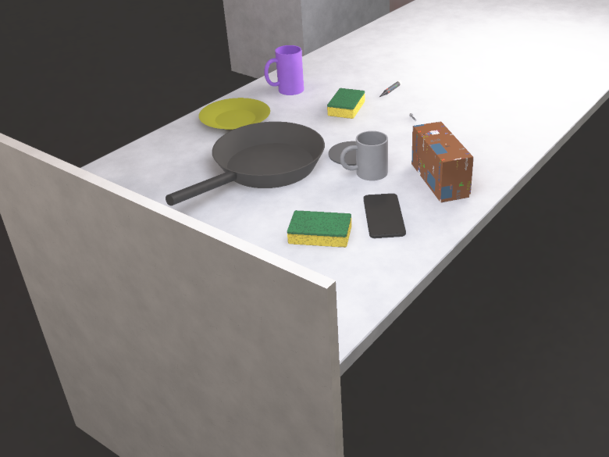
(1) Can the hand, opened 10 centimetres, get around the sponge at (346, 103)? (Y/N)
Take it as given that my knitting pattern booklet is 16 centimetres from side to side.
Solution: Y
